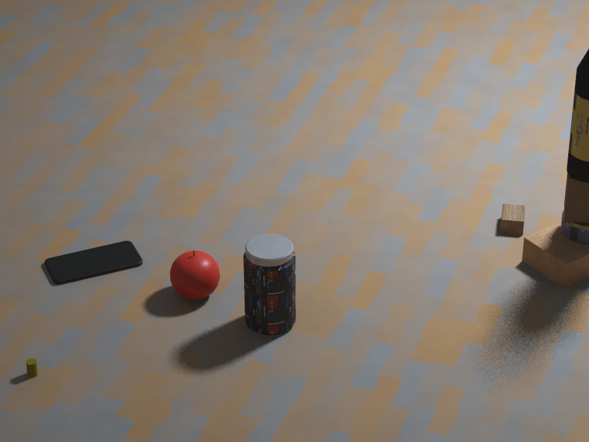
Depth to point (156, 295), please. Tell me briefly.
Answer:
Roughly 272 cm.
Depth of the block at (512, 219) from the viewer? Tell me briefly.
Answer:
Estimated at 286 cm.
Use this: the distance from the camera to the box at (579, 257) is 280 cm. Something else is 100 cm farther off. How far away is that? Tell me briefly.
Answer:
Going by the figure you gave, it's 380 cm.
